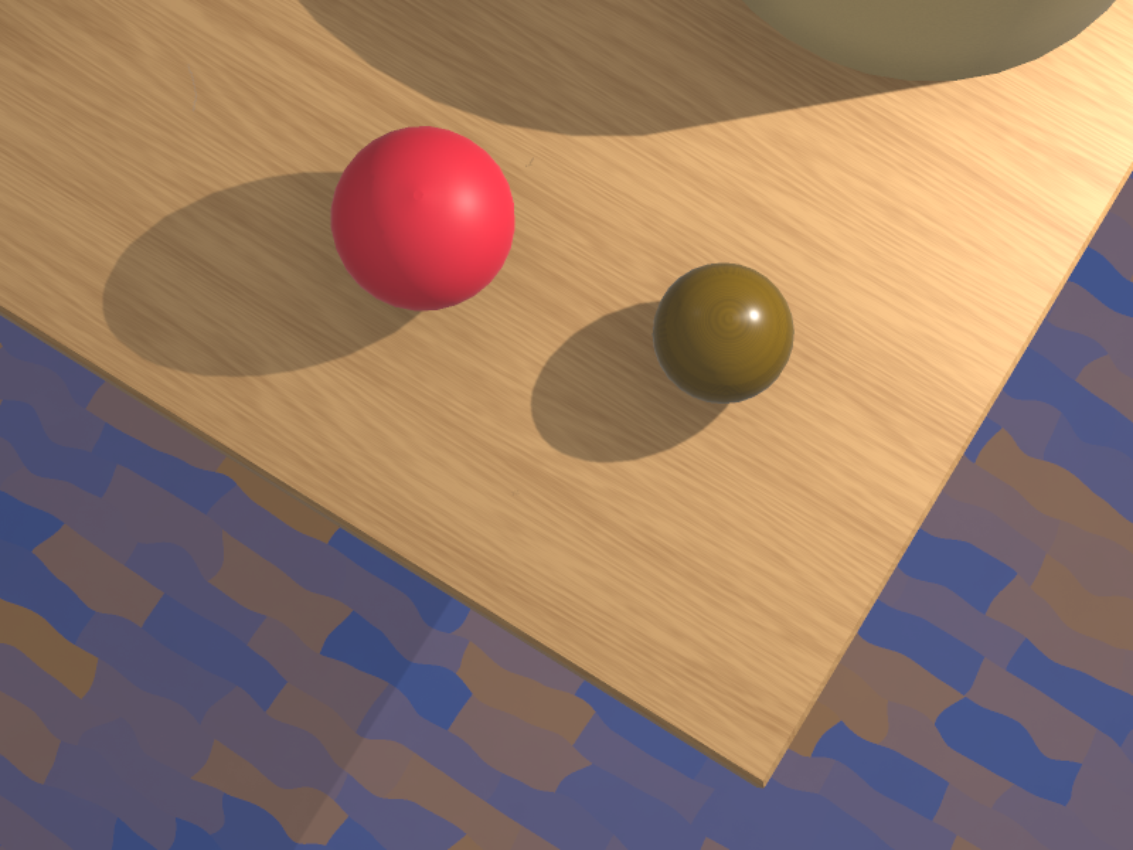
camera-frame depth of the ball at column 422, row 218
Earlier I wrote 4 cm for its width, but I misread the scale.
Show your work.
Physical size ≈ 6.4 cm
Edge pixels: (332, 218), (513, 218)
Size in the image = 513 - 332 = 181 px
Focal length ≈ 2150 px
Depth = focal length * physical size / size in the image = 2150 * 6.4 / 181 = 76.0 cm
